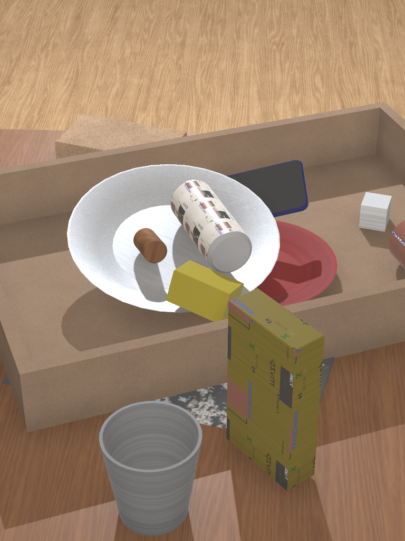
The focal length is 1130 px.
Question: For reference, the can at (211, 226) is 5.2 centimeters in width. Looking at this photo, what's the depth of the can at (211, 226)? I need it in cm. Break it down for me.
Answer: Real size = 5.2 cm (given)
Edges: (192, 240), (228, 212)
Size in the image = √((228 − 192)² + (240 − 212)²) = 46 px
Depth = focal length × real size ÷ size in the image = 1130 × 5.2 ÷ 46 = 127.7 cm
